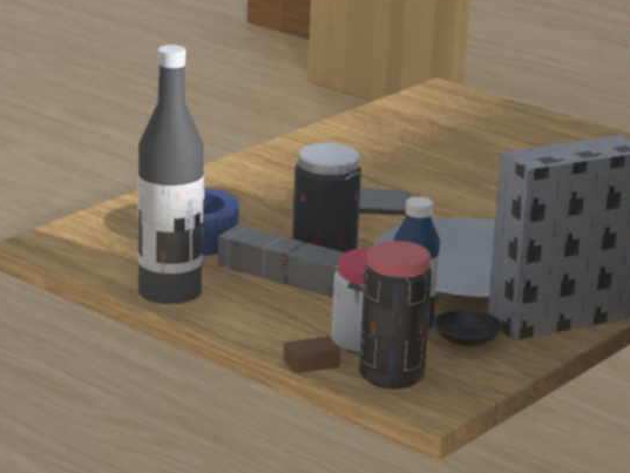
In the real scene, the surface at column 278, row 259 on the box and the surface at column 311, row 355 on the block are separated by 0.2 meters, point to point.
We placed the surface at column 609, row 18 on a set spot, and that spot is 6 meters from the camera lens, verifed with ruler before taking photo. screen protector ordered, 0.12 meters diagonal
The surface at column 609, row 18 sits 6 meters from the camera.
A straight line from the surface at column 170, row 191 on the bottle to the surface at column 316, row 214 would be 0.2 meters long.
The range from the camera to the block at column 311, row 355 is 2.1 meters.
